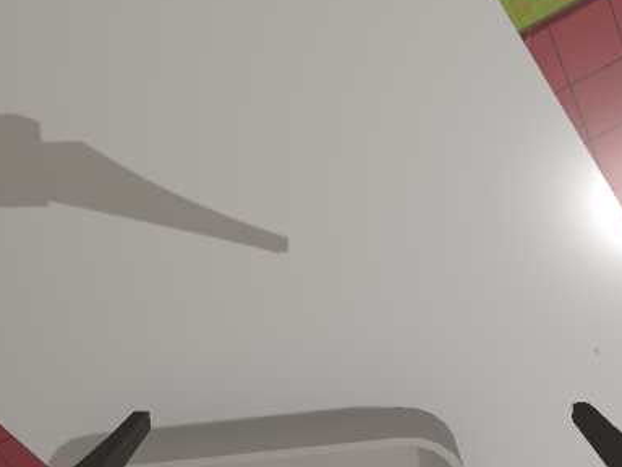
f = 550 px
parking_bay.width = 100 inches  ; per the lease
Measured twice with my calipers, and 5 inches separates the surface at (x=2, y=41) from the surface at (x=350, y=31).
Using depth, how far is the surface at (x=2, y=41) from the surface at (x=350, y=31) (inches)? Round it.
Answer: 5
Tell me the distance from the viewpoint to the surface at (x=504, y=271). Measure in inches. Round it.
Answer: 9
